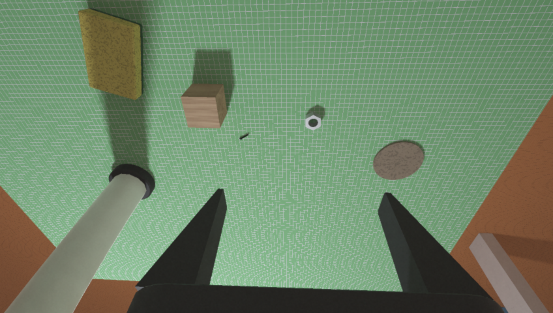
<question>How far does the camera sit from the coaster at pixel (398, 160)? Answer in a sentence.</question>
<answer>Relative to the camera, the coaster at pixel (398, 160) sits at a depth of 0.487 m.</answer>
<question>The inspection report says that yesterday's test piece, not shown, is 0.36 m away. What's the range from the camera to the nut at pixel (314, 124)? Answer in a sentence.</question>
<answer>Seen from the camera, the nut at pixel (314, 124) lies at a depth of 0.449 m.</answer>
